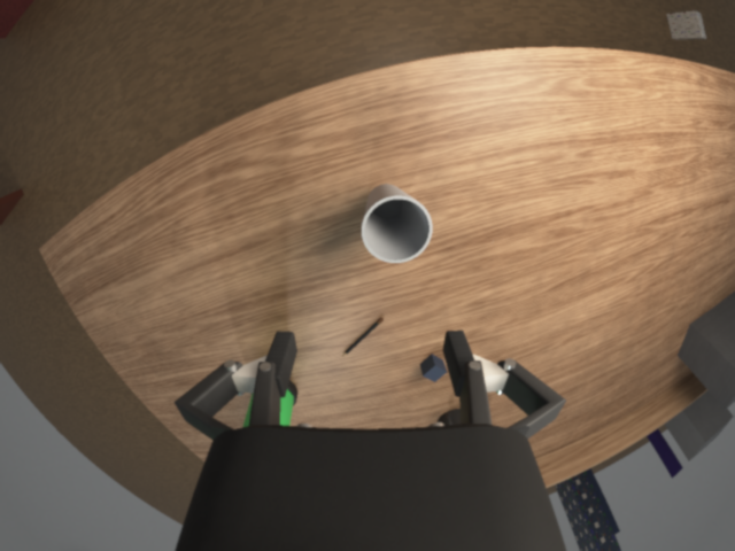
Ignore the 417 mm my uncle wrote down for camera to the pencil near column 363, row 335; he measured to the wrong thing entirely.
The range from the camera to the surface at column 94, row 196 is 1058 mm.
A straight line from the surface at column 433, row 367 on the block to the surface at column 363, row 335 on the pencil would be 131 mm long.
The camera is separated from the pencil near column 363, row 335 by 486 mm.
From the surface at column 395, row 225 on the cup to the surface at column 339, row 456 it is 335 mm.
